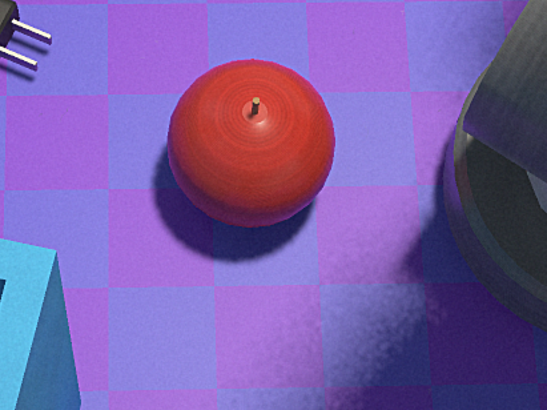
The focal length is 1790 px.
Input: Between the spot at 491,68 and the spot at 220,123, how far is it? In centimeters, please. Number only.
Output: 10.9
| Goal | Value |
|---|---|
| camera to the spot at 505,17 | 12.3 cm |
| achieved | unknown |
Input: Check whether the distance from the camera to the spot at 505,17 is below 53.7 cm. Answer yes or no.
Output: No.
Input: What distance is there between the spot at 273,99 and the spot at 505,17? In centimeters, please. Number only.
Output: 13
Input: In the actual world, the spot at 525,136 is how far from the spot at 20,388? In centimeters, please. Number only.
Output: 19.8
